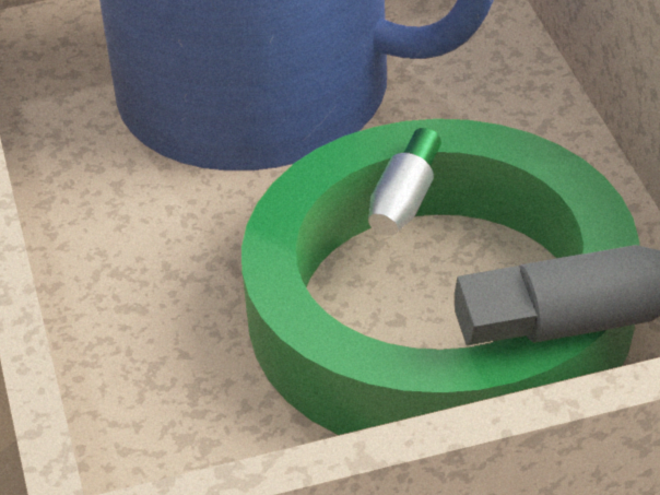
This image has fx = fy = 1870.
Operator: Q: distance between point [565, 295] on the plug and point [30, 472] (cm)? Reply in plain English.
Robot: Measured point to point, point [565, 295] on the plug and point [30, 472] are 14.4 centimetres apart.
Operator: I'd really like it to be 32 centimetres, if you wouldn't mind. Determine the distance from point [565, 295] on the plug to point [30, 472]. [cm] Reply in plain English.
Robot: Between point [565, 295] on the plug and point [30, 472], the distance is 14.4 centimetres.
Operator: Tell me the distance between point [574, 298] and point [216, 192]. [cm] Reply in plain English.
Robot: The direct distance between point [574, 298] and point [216, 192] works out to 13.6 centimetres.
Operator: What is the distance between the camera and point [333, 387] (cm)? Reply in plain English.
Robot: Along the camera's viewing axis, point [333, 387] is 47.1 centimetres out.
